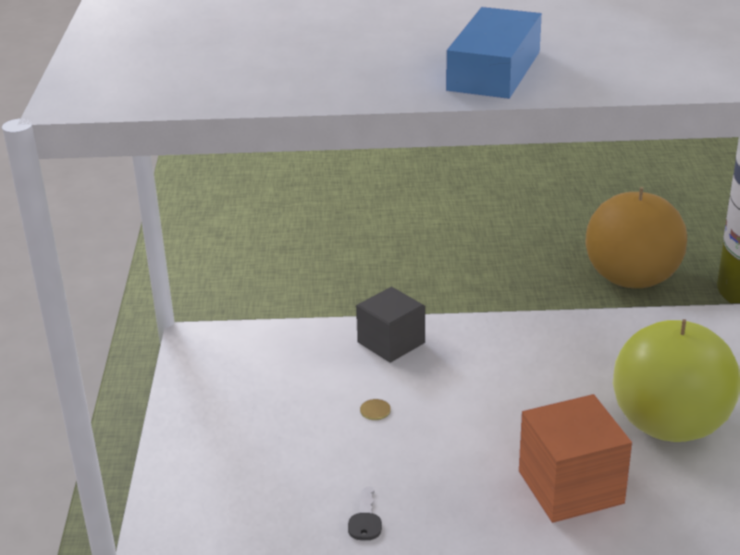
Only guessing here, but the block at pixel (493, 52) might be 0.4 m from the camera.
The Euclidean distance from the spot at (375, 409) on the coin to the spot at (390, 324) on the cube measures 0.06 m.
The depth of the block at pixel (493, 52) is 0.52 m.
